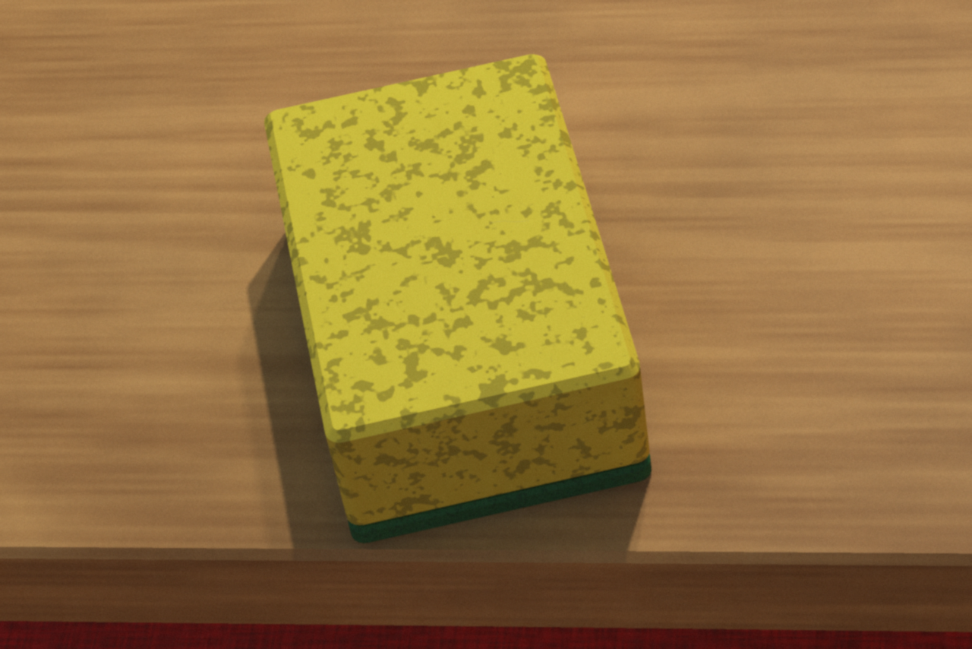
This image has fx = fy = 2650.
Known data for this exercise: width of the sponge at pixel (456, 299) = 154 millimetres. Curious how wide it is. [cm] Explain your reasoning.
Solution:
Real size = 15.4 cm, as given
Answer: 15.4 cm
